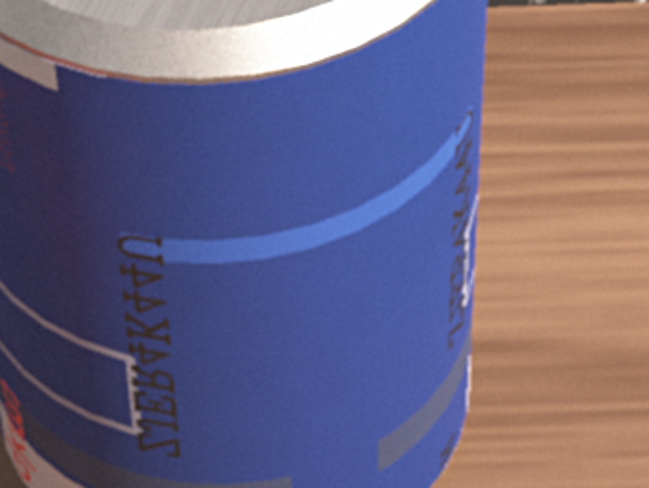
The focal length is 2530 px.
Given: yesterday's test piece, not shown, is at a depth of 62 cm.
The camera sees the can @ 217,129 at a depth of 30.4 cm.
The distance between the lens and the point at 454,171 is 33.7 cm.
